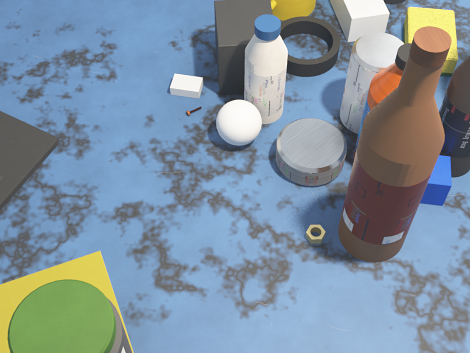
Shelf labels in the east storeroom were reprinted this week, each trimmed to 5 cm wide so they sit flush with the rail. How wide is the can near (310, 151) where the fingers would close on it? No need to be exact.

~8 cm

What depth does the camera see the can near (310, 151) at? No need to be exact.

~81 cm

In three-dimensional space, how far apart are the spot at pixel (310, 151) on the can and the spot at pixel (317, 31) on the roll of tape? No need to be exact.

~24 cm

